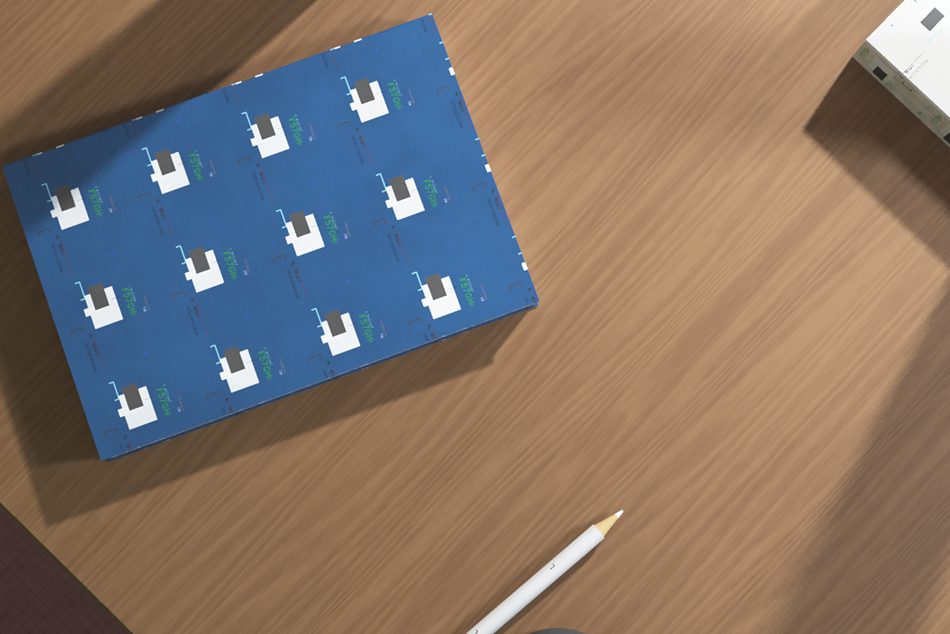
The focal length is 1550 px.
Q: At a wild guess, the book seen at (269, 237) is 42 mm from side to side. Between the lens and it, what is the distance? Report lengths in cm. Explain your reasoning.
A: Actual size ≈ 16.6 cm
Endpoints: (215, 91), (321, 384)
Size in pixels = √((321 - 215)² + (384 - 91)²) = 312 px
Distance = focal length × actual size / size in pixels = 1550 × 16.6 / 312 = 82.5 cm
